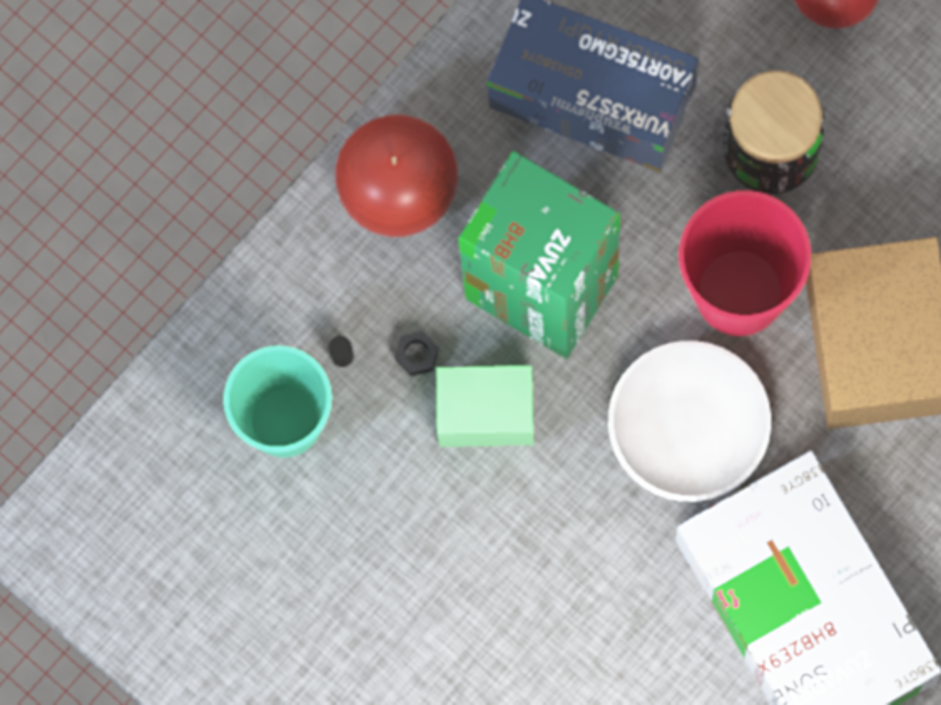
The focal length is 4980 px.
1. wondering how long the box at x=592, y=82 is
0.13 meters.
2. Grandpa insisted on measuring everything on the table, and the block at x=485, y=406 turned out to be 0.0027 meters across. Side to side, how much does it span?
It looks closer to 0.06 meters, so I'd double-check that 0.0027 meters.
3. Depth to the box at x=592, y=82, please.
3.25 meters.
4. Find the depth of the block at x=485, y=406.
3.22 meters.
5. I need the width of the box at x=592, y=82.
0.08 meters.
